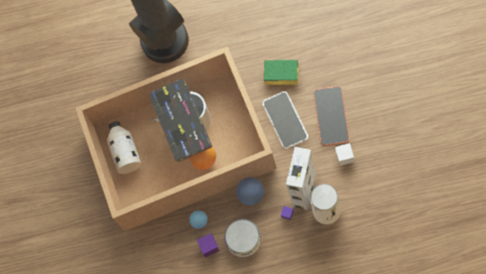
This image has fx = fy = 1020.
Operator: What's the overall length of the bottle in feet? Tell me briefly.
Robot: Along its longest axis, the bottle measures 0.4 feet.
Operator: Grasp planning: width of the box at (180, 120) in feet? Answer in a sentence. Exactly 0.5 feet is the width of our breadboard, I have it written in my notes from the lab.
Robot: The span of the box at (180, 120) from edge to edge is 0.3 feet.
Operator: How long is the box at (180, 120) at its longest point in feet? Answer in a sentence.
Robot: The true length of the box at (180, 120), not its pixel size, is 0.6 feet.
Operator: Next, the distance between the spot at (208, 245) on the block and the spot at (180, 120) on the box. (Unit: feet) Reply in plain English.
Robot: Straight-line distance, the spot at (208, 245) on the block to the spot at (180, 120) on the box: 1 foot.
